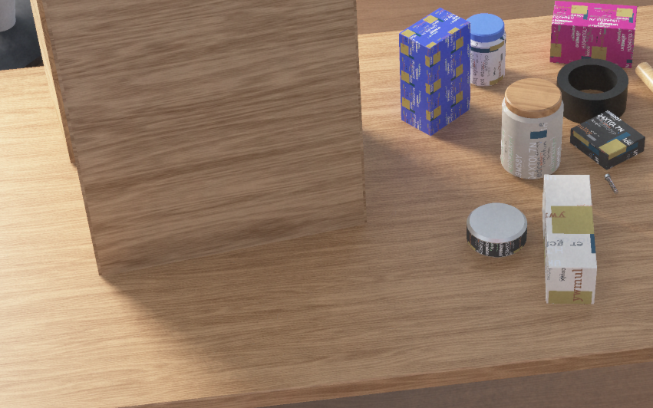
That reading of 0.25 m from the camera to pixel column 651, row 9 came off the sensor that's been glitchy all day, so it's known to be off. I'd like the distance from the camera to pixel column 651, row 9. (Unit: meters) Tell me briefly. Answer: The range from the camera to pixel column 651, row 9 is 2.61 m.
